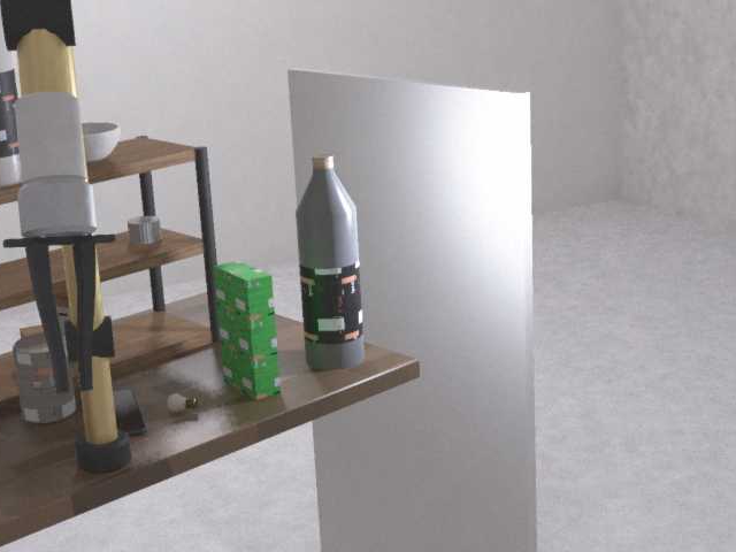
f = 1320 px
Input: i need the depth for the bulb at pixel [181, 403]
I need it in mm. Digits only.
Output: 1809
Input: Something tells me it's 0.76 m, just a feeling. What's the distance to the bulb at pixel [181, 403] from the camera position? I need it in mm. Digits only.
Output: 1809
